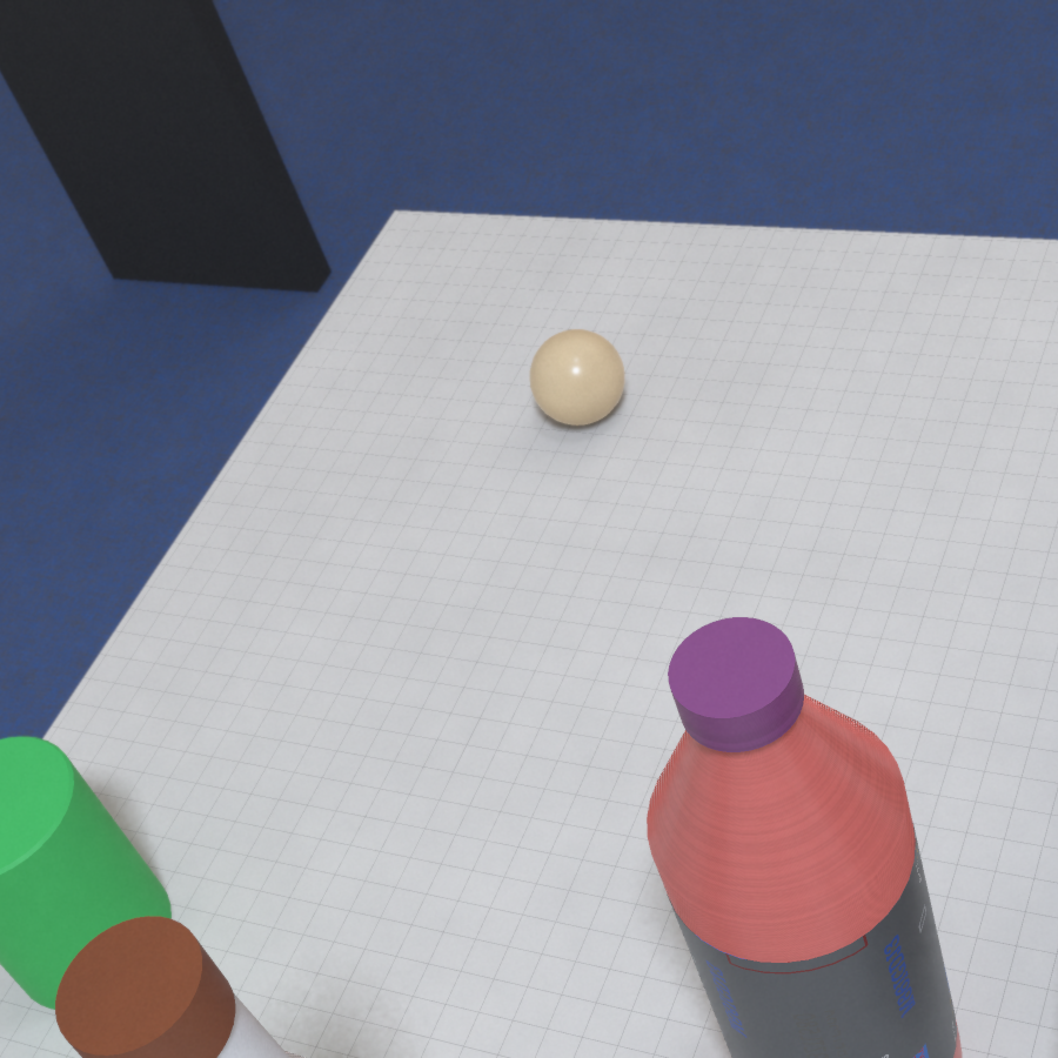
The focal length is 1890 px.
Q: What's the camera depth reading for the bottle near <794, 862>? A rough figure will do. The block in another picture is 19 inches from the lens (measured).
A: Depth: 18 inches.
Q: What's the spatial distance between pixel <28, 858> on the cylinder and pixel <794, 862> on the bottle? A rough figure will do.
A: Approximately 11 inches.
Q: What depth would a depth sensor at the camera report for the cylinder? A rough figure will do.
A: Its depth is about 23 inches.
